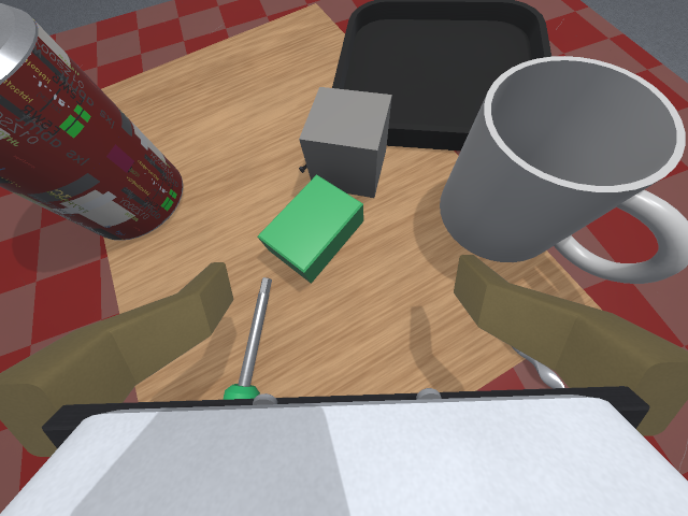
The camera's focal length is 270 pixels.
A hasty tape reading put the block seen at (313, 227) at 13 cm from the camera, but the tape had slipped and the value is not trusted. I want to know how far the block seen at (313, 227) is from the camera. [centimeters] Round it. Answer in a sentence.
The distance between the lens and the block seen at (313, 227) is 16 cm.
